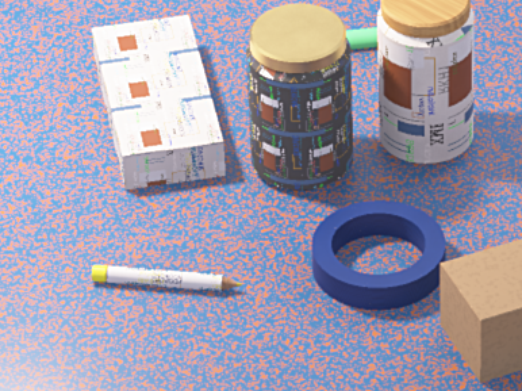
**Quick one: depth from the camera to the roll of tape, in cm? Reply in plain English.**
The roll of tape has a depth from the camera of 264 centimetres.

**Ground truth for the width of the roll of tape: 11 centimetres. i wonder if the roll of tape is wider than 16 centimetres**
No

